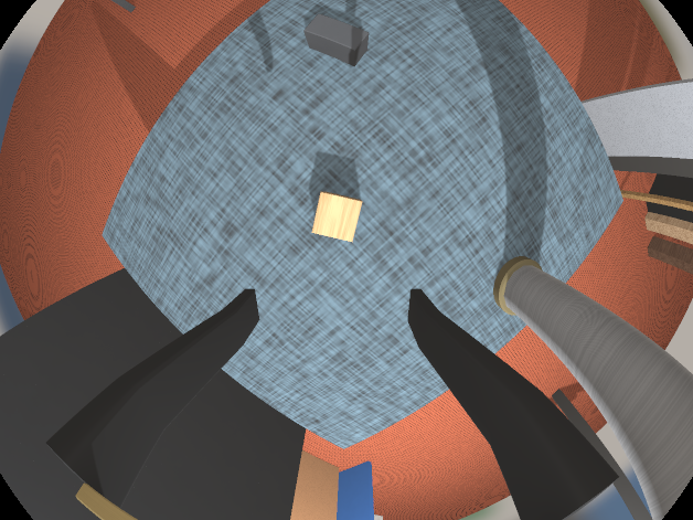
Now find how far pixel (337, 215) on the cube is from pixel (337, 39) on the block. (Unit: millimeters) About 208 millimetres.
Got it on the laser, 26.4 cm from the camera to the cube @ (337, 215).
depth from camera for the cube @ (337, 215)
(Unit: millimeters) 264 millimetres.
